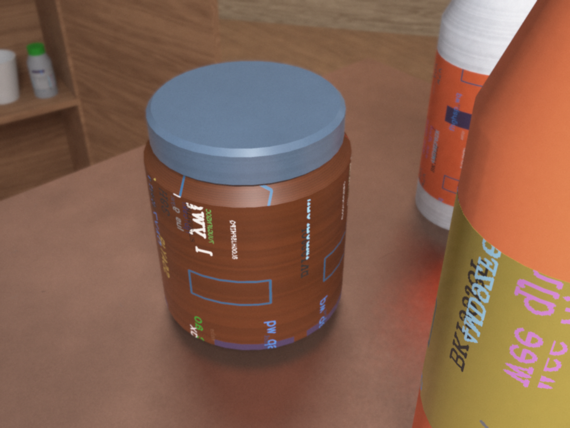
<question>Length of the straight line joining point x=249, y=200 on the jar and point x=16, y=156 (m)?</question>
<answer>1.294</answer>
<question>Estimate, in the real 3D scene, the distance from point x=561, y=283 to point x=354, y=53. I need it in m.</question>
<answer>2.719</answer>
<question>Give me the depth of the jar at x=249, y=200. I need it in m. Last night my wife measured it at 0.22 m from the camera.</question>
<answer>0.22</answer>
